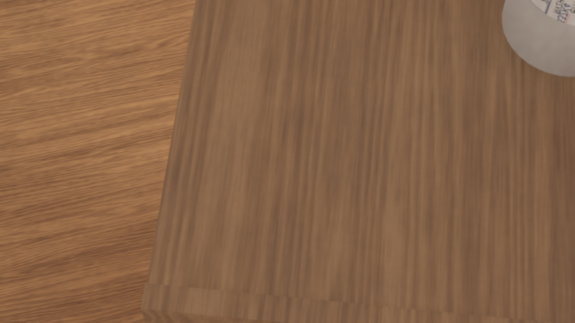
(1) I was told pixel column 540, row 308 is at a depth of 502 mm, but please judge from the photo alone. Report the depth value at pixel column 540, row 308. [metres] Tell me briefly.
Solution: That's 0.465 m.
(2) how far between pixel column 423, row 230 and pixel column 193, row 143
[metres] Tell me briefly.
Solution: ~0.11 m
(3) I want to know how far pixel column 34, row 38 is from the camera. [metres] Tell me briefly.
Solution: Depth: 2.143 m.
